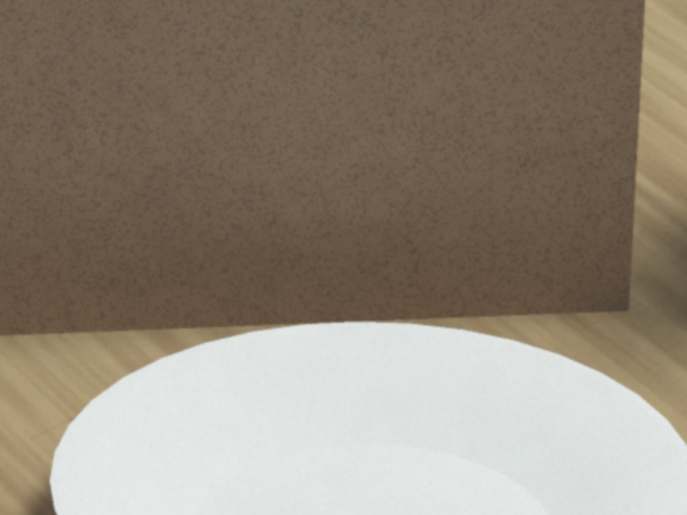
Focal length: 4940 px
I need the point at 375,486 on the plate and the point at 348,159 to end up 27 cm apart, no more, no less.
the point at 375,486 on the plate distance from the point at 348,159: 11 cm.
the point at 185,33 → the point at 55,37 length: 4 cm.
